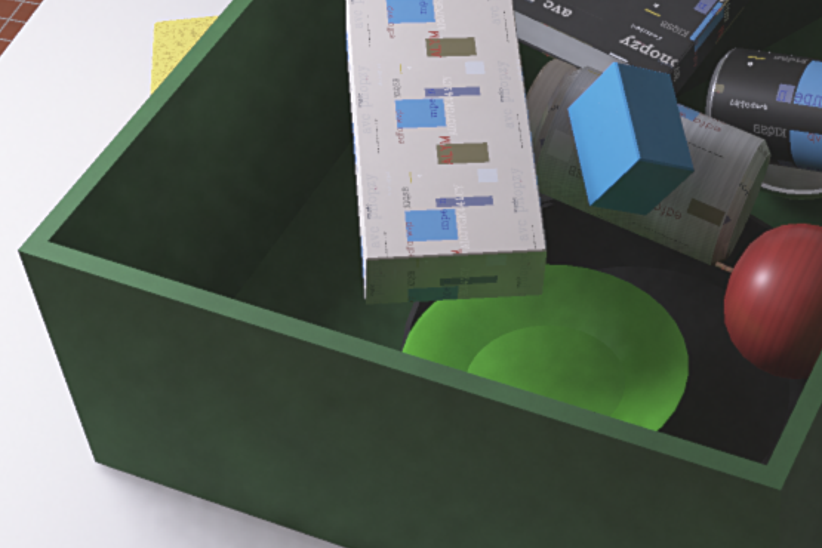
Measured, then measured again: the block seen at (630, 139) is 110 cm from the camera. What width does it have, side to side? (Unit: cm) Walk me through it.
Depth = 110.0 cm (your figure)
Opposite edges: (578, 151), (681, 125)
Span in the image = √((681 − 578)² + (151 − 125)²) = 106 px
Focal length ≈ 2090 px
True span = depth × span in the image / focal length = 110.0 × 106 / 2090 = 5.6 cm
